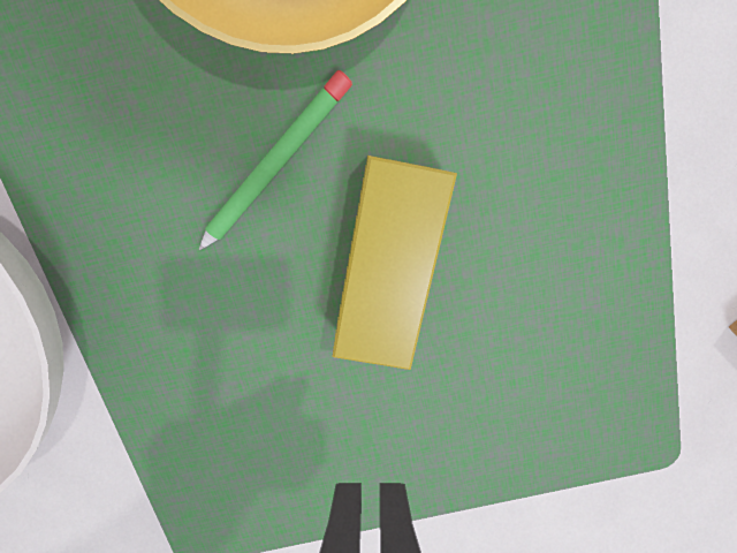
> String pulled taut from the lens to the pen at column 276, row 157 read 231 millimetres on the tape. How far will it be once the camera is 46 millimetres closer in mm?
185
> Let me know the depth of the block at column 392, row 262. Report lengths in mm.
218
